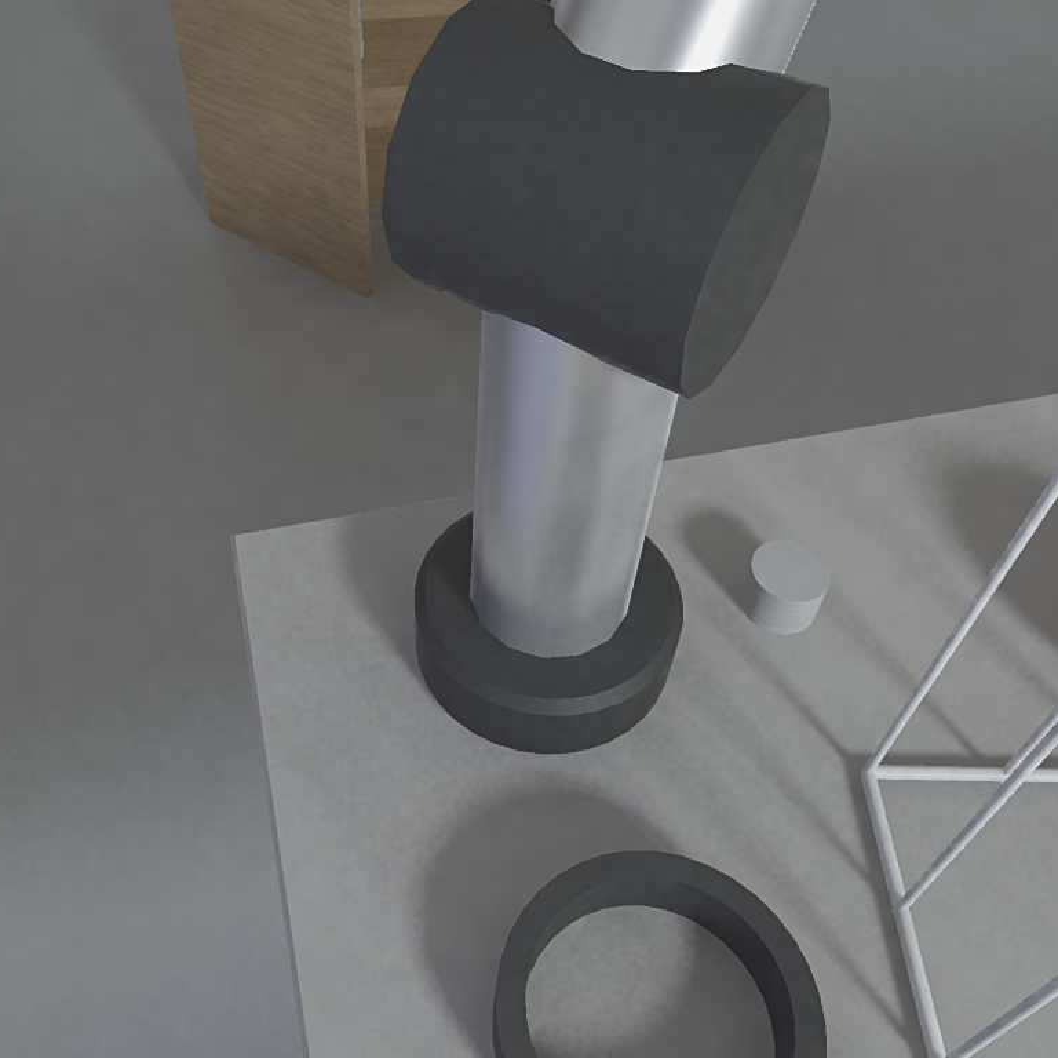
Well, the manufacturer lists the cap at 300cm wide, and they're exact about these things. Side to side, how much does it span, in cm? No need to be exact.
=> 300cm can't be right. It looks like about 3cm.
